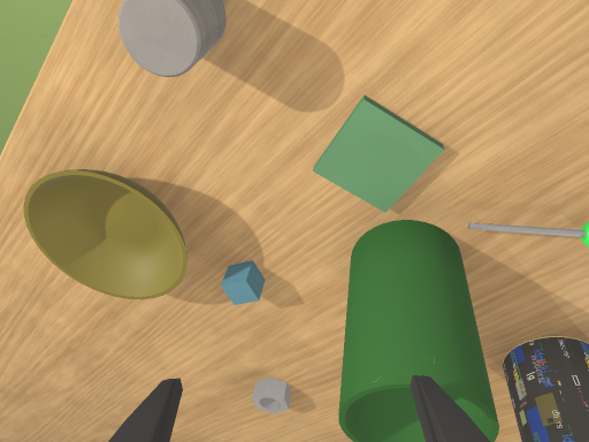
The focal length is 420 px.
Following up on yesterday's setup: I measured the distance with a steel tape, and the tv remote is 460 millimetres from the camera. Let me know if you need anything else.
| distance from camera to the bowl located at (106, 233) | 313 millimetres |
